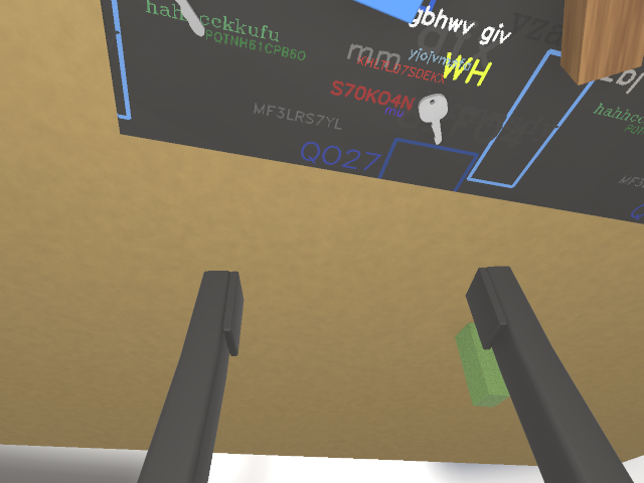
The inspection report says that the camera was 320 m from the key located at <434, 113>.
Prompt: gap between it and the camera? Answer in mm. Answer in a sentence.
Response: It looks closer to 321 millimeters, so I'd double-check that 320 m.

